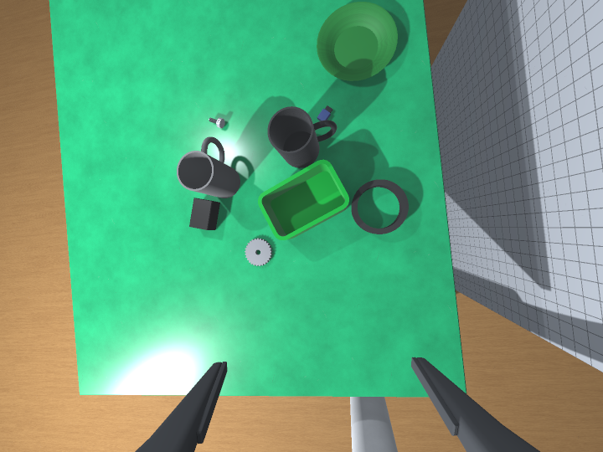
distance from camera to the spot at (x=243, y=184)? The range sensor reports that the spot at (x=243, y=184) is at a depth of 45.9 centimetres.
45.9 centimetres.
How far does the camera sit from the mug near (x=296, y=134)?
44 centimetres.
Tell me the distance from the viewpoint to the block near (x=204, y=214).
43.8 centimetres.
